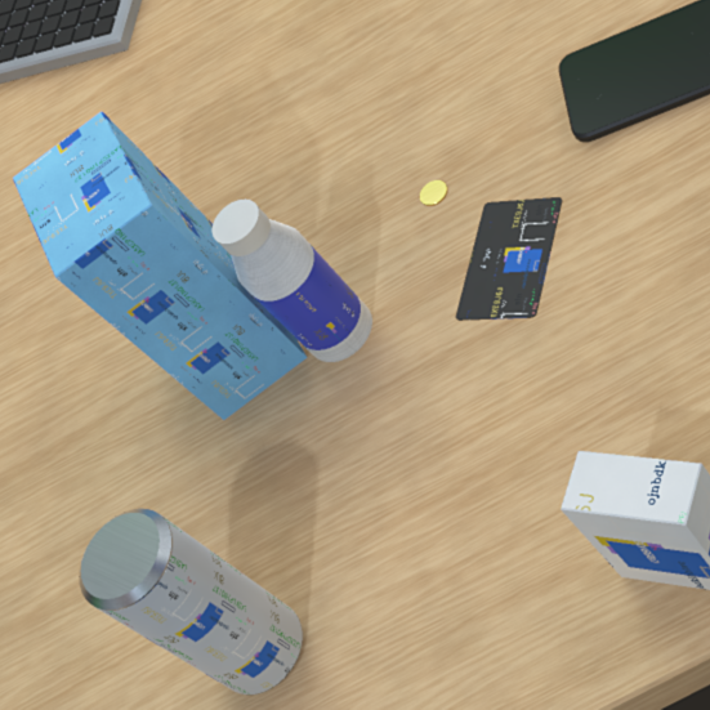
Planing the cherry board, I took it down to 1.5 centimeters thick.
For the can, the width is 5.1 centimeters.
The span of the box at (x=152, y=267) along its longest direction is 19.1 centimeters.
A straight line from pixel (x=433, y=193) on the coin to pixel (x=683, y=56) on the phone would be 18.1 centimeters long.
